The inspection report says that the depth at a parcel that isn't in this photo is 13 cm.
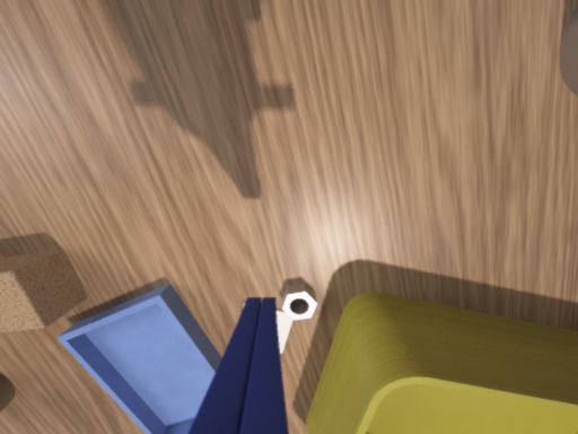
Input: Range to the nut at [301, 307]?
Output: Approx. 19 cm.
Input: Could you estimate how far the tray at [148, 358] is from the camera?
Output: Approx. 22 cm.
